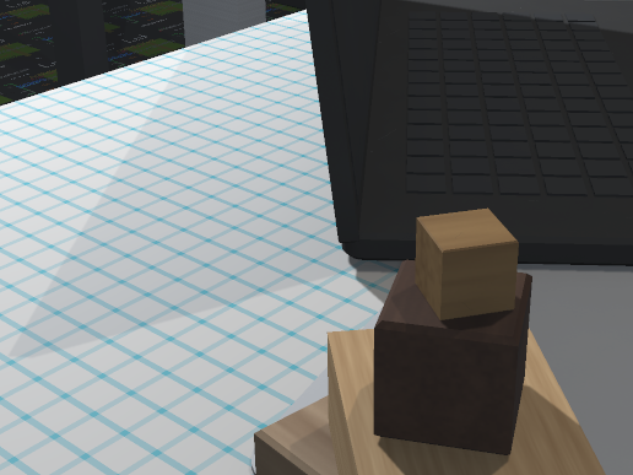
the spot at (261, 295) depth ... 41.5 centimeters
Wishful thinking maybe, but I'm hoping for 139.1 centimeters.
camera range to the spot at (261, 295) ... 41.5 centimeters
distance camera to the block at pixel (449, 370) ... 23.7 centimeters
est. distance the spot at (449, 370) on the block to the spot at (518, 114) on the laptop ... 31.4 centimeters
